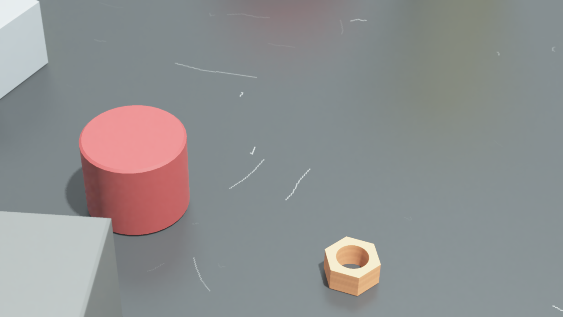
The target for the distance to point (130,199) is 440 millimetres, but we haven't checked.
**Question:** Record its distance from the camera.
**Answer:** About 346 millimetres.

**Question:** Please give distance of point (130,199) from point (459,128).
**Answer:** About 132 millimetres.

